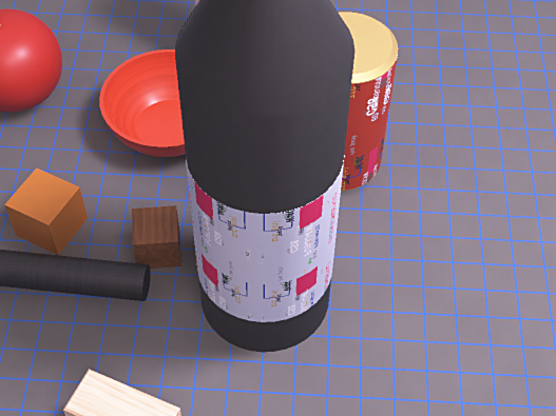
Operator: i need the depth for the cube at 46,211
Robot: Roughly 65 cm.
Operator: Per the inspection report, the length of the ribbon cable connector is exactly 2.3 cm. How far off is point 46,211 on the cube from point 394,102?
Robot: Roughly 28.7 cm.
